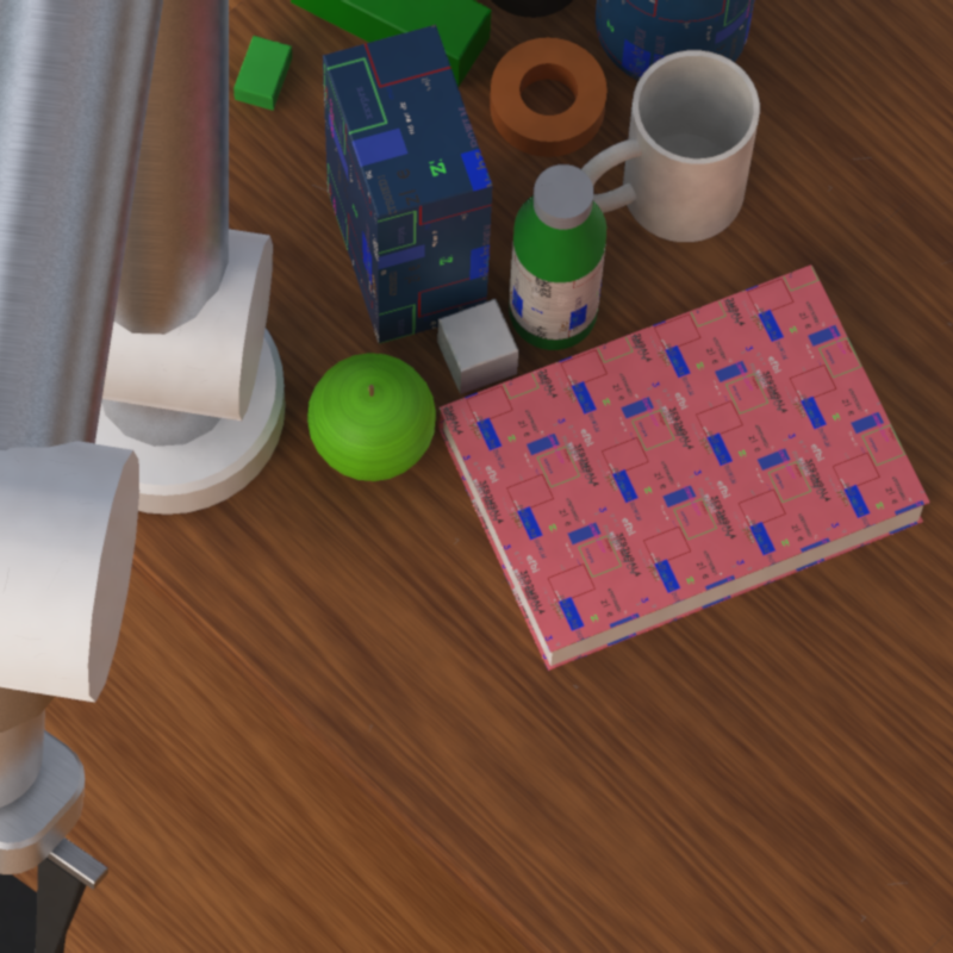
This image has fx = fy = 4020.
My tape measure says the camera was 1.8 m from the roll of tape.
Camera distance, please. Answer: 1.8 m
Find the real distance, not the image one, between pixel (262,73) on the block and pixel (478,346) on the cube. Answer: 0.17 m
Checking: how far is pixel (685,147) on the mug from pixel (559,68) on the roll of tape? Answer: 0.07 m
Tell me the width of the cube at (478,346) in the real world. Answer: 0.03 m
